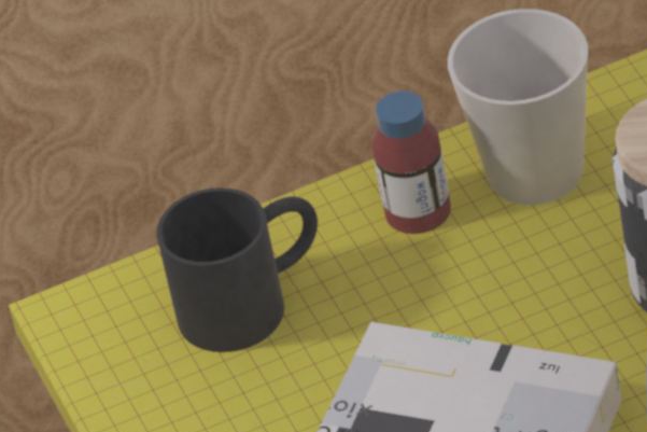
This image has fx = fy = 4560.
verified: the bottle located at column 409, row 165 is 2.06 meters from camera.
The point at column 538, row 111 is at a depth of 2.04 meters.
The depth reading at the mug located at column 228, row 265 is 2.02 meters.
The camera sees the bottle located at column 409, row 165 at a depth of 2.06 meters.
